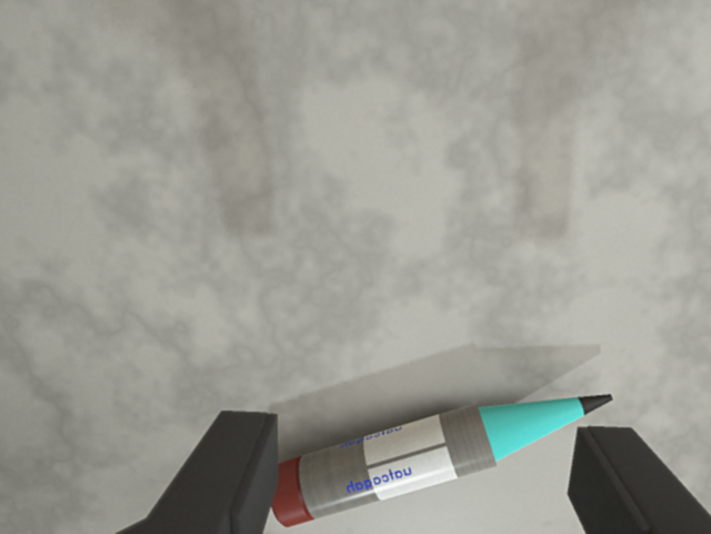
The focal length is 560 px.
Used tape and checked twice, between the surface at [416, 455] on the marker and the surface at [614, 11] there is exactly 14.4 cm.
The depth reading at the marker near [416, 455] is 17.3 cm.
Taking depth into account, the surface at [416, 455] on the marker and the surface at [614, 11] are 14.4 cm apart.
